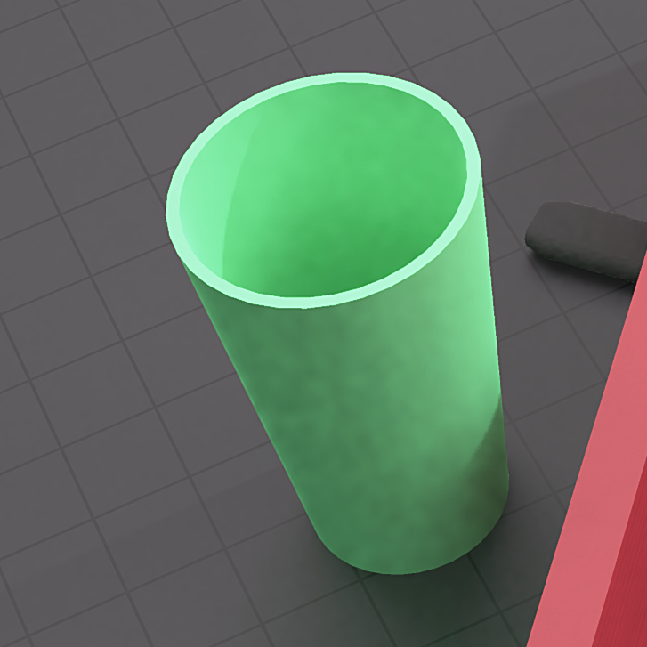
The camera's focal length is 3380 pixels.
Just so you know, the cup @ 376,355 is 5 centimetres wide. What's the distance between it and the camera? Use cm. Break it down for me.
Real size ~ 5.0 cm (your figure)
Endpoints: (242, 383), (489, 260)
Apparent size = sqrt((489 - 242)**2 + (383 - 260)**2) = 276 px
Distance = focal length * real size / apparent size = 3380 * 5.0 / 276 = 61.2 cm
